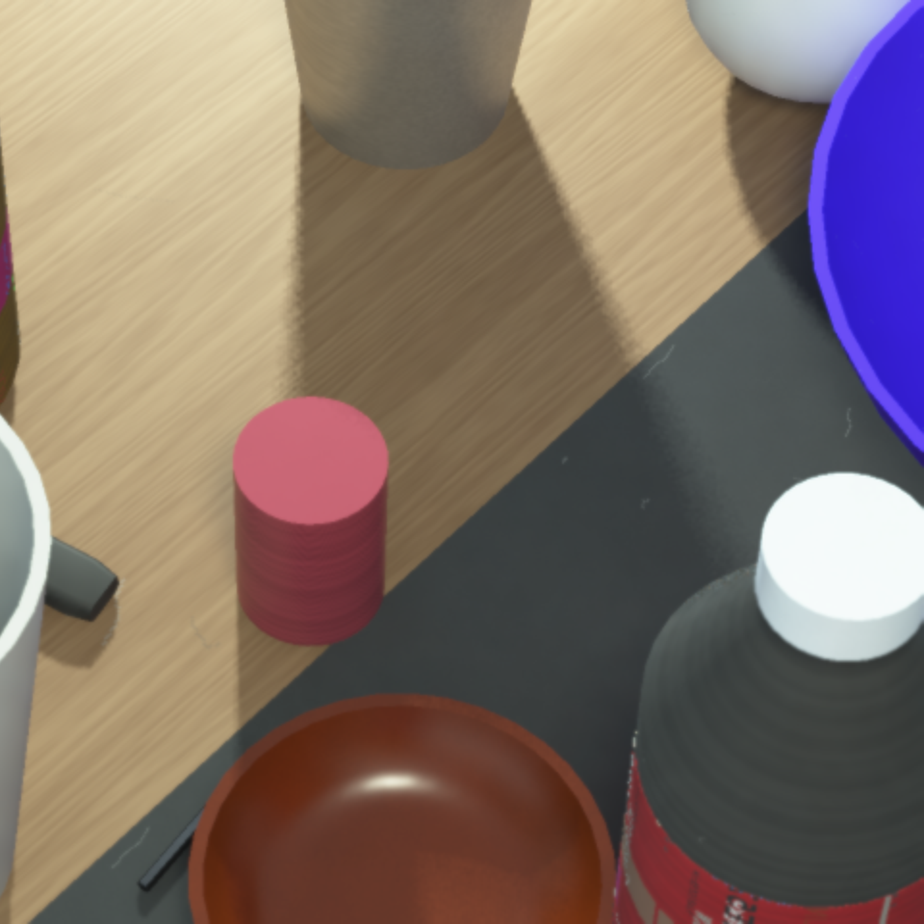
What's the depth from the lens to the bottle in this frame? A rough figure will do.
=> That's 70 cm.
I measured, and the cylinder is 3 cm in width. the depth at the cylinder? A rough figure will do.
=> It's 79 cm away.
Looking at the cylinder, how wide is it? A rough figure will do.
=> Using the given value, 3 cm.
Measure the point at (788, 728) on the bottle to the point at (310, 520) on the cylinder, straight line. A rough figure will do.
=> Straight line: 16 cm.
